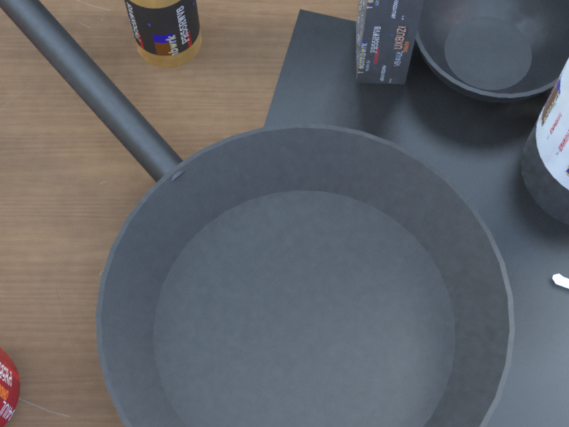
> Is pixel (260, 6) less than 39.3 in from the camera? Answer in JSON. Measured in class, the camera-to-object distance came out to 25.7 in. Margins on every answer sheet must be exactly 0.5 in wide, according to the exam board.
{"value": true}
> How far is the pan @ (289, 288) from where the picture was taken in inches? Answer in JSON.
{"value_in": 22}
